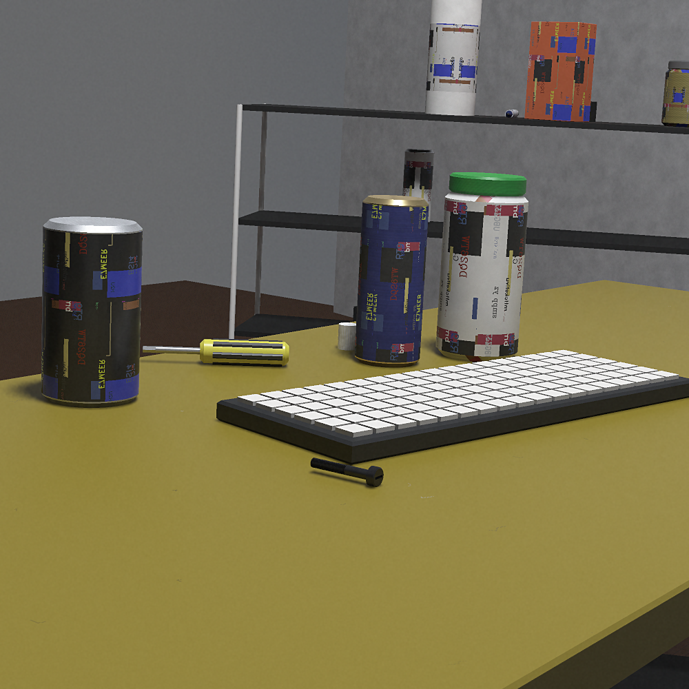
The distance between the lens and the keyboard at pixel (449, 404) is 93 centimeters.
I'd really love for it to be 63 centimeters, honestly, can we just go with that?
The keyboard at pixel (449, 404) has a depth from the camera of 93 centimeters.
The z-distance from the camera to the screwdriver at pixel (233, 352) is 110 centimeters.
